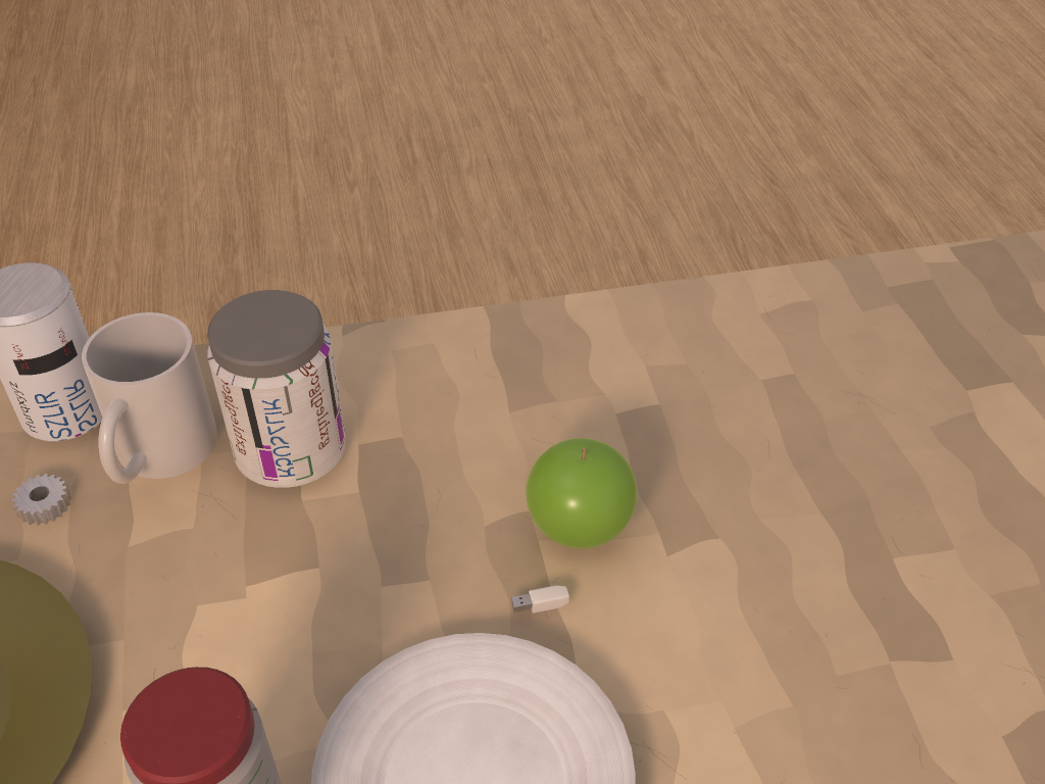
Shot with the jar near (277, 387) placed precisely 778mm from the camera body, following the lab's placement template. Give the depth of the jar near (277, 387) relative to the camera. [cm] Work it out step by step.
Depth = 77.8 cm (as stated)
So the depth is 77.8 cm.
